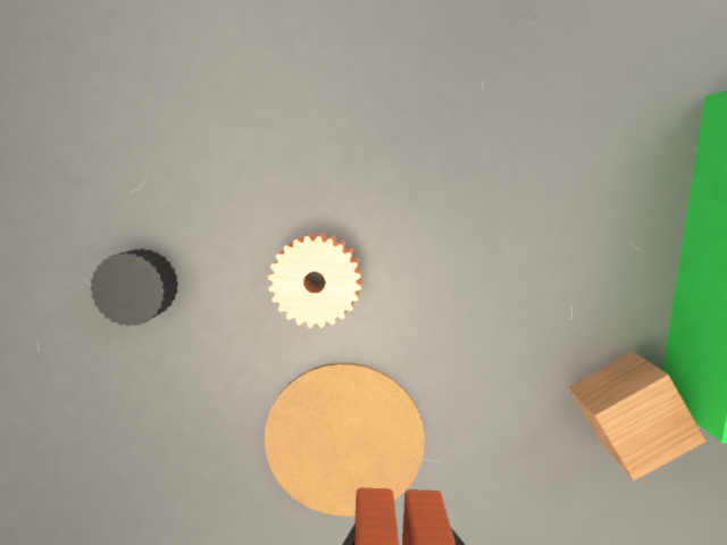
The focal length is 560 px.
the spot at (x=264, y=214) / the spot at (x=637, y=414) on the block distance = 21.8 cm
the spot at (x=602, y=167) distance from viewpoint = 29.9 cm
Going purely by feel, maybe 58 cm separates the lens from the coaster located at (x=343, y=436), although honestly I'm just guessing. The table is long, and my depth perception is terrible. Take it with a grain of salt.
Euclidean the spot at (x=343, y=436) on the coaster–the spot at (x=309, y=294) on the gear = 9 cm
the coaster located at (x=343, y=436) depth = 32.2 cm
